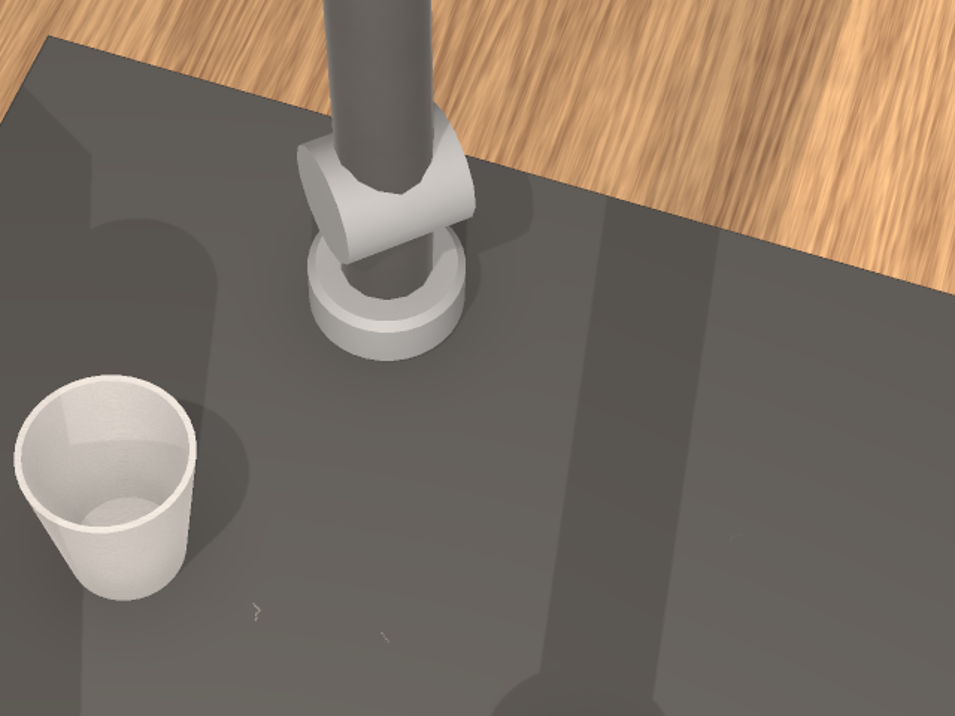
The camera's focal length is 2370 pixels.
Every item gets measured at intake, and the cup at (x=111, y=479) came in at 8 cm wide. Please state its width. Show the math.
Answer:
Physical size = 8.0 cm (as stated)
No estimate is needed, so the answer is 8.0 cm.
